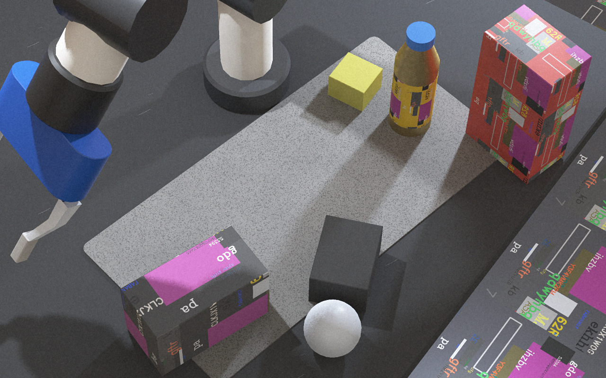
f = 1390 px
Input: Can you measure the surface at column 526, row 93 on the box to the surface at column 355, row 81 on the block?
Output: 0.7 feet.
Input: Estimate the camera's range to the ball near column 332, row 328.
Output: 4.4 feet.
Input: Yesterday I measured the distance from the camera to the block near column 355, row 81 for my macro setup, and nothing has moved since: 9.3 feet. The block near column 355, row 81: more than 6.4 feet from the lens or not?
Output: Yes.
